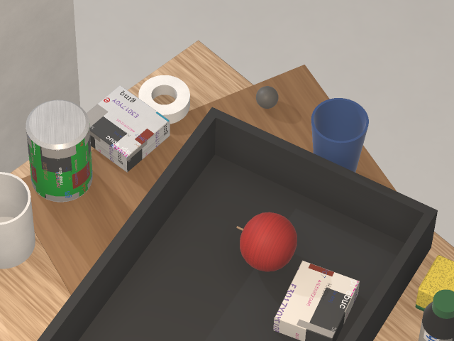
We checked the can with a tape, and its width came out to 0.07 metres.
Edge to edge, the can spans 0.07 metres.
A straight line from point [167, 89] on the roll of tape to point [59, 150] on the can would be 0.22 metres long.
